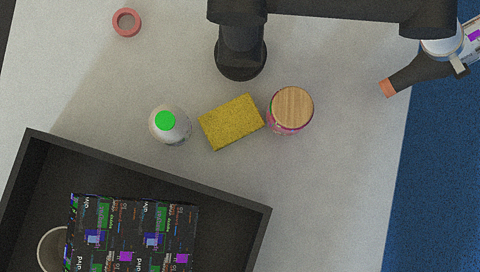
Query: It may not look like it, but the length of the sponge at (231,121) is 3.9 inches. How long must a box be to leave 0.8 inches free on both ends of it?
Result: It works out to 5.5 inches.
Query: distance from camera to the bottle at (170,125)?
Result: The depth is 40.1 inches.
